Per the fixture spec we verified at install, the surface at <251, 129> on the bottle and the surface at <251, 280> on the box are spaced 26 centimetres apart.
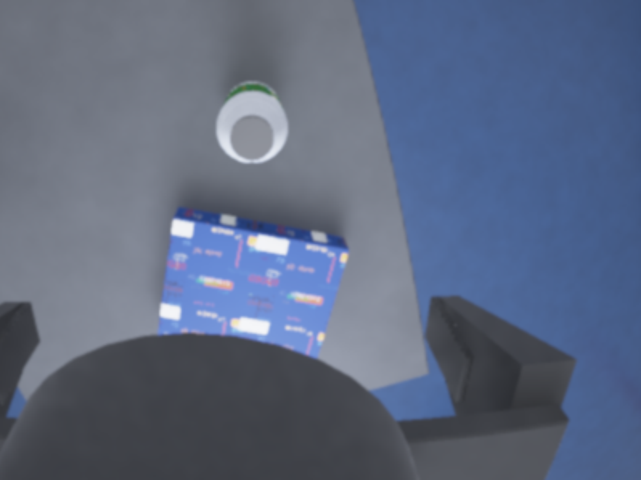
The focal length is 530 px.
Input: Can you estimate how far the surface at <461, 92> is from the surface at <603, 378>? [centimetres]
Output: around 147.1 centimetres
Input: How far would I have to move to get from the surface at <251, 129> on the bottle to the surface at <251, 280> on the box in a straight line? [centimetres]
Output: 26 centimetres
